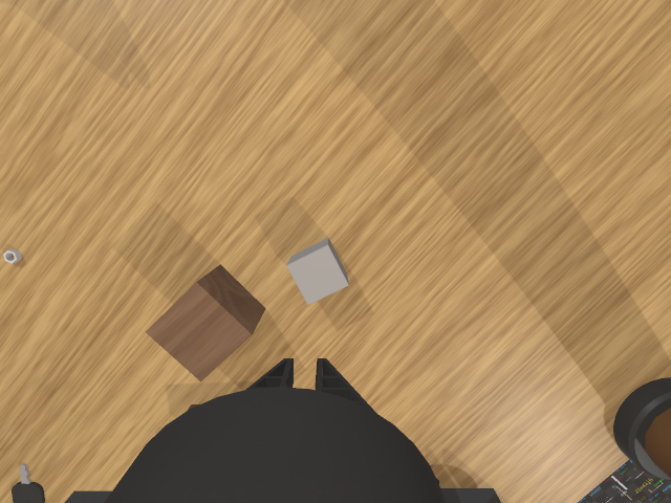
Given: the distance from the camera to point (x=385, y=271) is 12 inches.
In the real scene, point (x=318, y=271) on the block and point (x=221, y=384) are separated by 6 inches, point to point.
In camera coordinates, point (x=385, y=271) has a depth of 12 inches.
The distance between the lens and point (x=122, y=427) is 13 inches.
